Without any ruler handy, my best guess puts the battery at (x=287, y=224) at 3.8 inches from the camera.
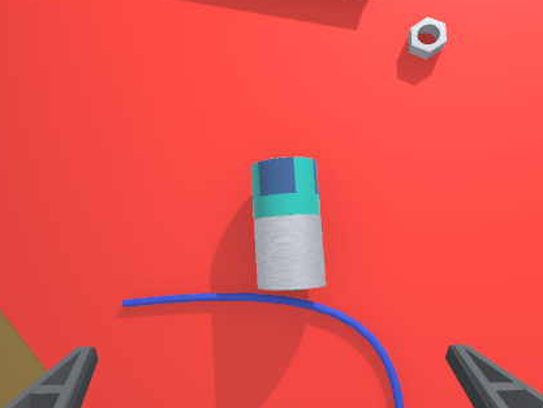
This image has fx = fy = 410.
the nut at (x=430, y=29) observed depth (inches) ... 8.5
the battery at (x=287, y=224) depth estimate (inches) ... 7.3
